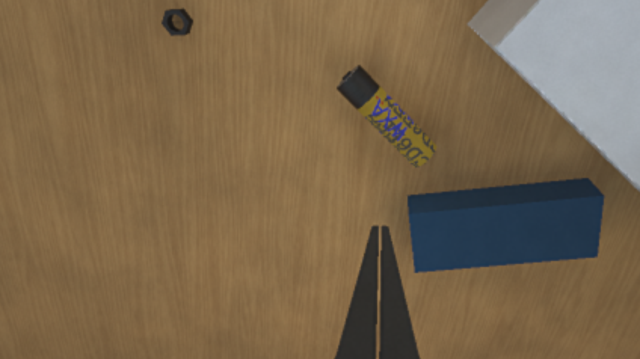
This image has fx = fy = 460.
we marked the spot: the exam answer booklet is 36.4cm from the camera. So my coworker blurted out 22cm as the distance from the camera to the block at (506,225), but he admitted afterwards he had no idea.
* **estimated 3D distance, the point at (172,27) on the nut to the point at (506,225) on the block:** 21.8cm
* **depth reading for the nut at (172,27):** 26.3cm
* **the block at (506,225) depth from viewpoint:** 26.2cm
